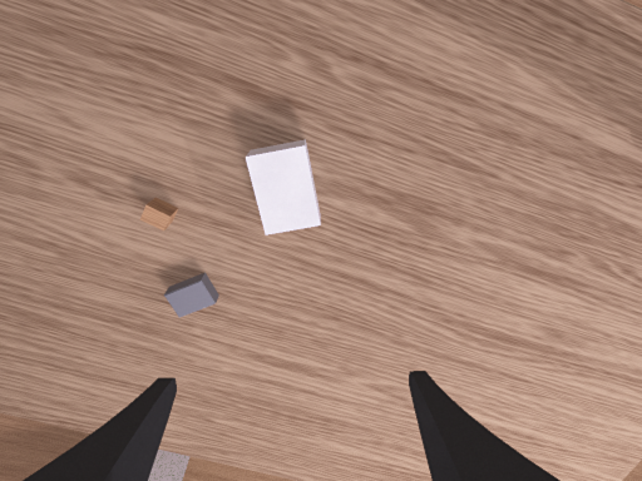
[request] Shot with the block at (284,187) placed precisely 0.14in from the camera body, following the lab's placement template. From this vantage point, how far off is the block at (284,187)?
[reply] I think there's been a mix-up: it looks like 16.7in, not 0.14in.
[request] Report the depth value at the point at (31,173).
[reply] Estimated at 17.8in.
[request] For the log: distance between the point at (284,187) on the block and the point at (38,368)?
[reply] My estimate is 17.4in.
